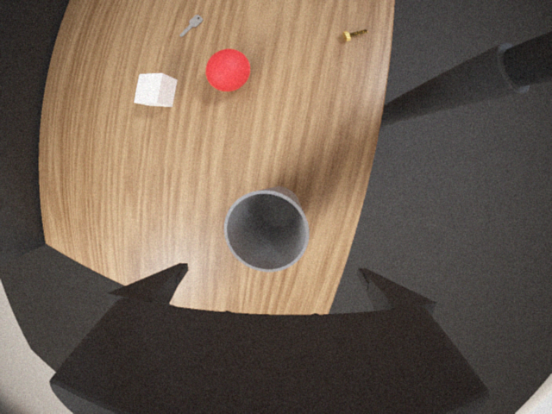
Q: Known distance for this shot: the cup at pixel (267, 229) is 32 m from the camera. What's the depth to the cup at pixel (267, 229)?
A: About 32.3 cm, going by the photo. Is 32 m a typo?
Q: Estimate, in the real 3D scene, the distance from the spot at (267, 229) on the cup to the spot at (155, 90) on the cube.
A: approx. 24.4 cm
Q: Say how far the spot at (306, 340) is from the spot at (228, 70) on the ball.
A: approx. 27.5 cm
